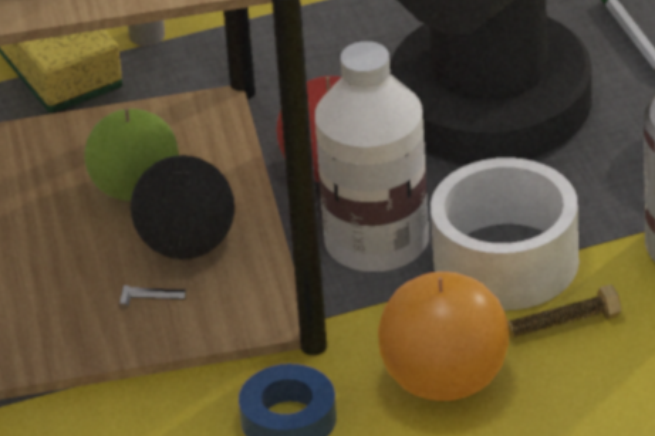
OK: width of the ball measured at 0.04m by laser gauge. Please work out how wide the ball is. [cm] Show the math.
True size ≈ 4.0 cm (as stated)
So the width is 4.0 cm.
